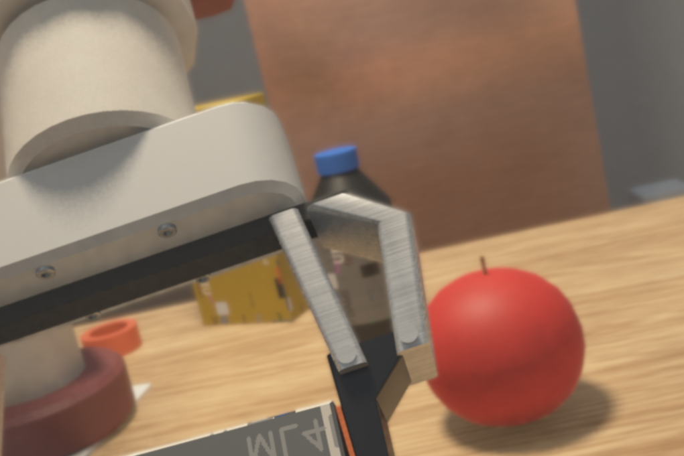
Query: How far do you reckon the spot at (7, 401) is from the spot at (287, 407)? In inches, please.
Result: 6.7 inches
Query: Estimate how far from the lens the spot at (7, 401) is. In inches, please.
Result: 20.9 inches
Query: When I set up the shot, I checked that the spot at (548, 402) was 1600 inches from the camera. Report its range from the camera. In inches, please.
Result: Roughly 16.8 inches. The 1600 inches figure must have the wrong number or unit.
